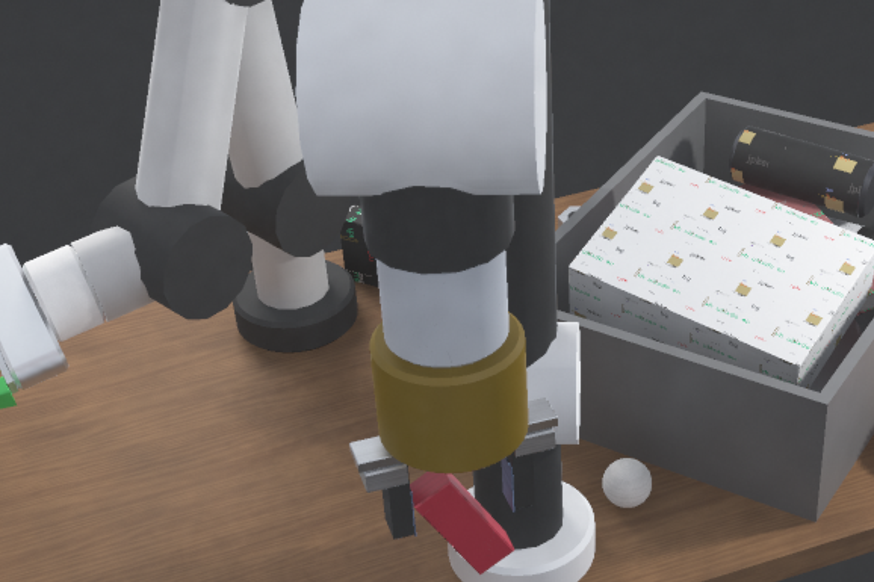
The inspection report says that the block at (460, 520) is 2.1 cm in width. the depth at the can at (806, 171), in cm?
122.7 cm
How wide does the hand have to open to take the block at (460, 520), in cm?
2.1 cm
